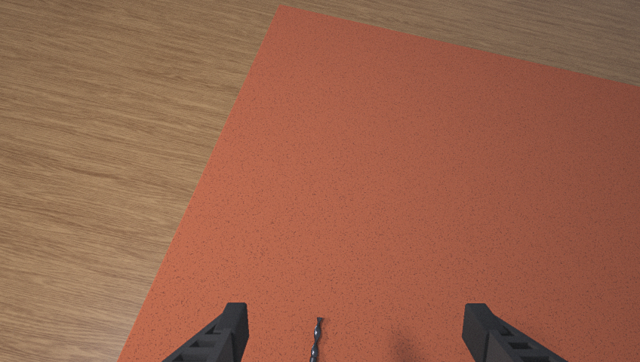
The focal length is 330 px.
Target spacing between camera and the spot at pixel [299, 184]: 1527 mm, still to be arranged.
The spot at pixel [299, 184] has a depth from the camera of 455 mm.
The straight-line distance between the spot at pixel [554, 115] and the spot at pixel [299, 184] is 480 mm.
